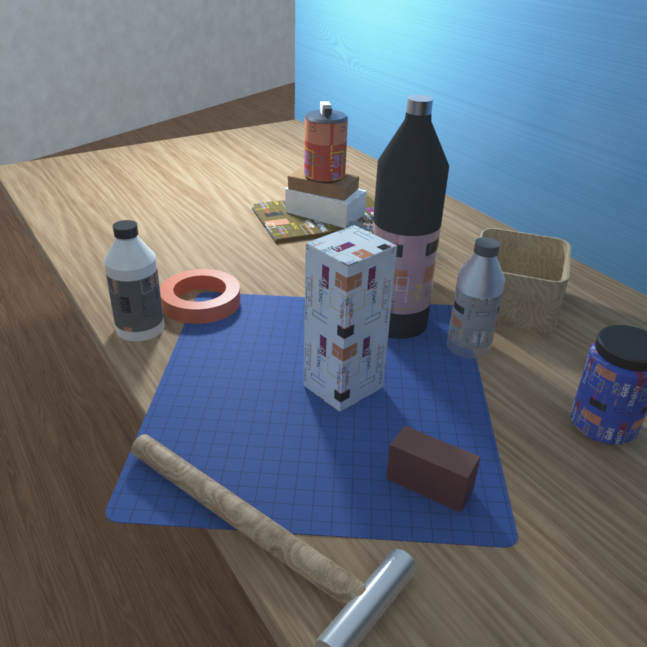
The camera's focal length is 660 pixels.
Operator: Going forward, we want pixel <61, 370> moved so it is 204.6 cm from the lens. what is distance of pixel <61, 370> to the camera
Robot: Roughly 180 cm.
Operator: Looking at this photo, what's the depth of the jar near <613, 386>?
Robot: Roughly 69.4 cm.
